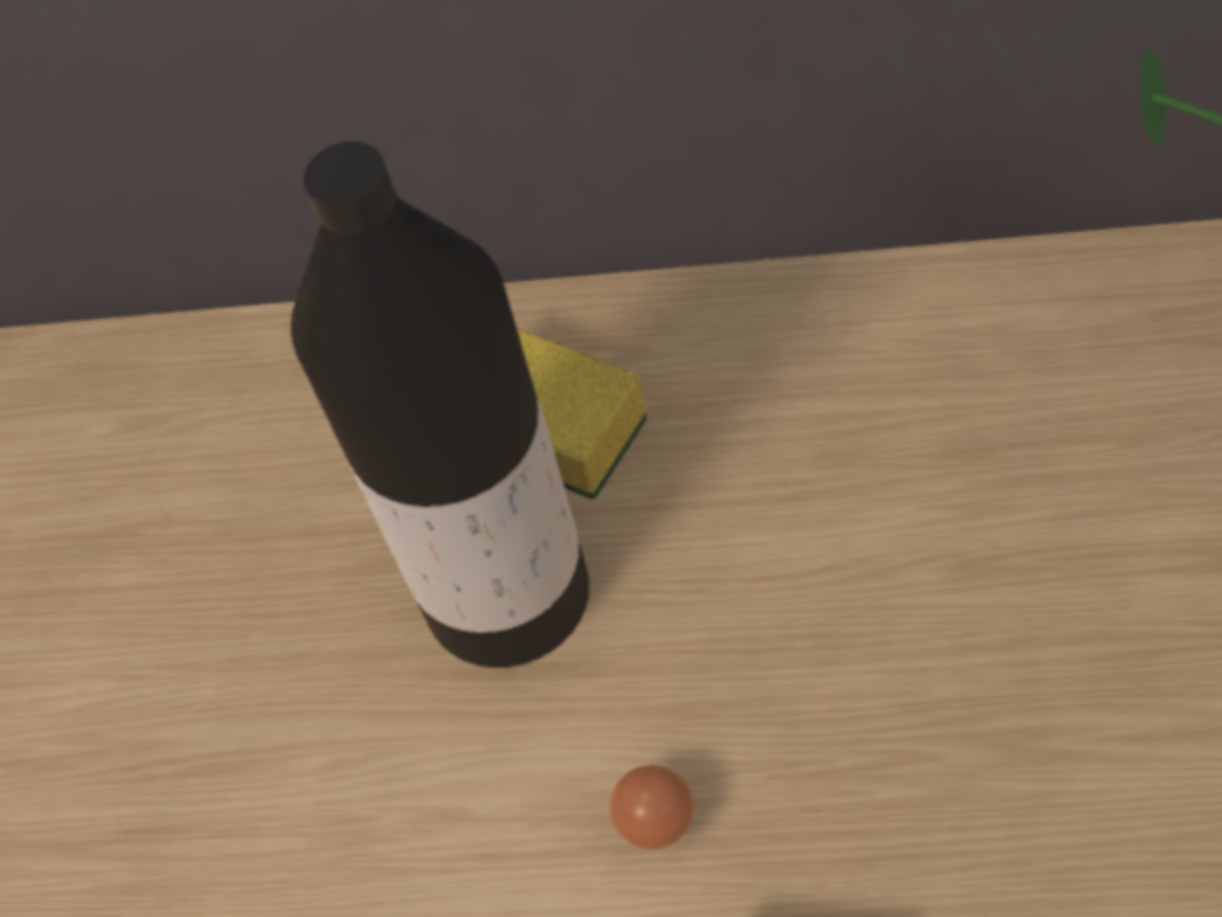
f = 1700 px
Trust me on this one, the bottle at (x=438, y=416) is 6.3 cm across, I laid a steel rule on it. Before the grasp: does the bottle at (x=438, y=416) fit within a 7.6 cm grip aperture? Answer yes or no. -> Yes.
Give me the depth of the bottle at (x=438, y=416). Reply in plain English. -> The bottle at (x=438, y=416) sits 50.8 cm from the camera.
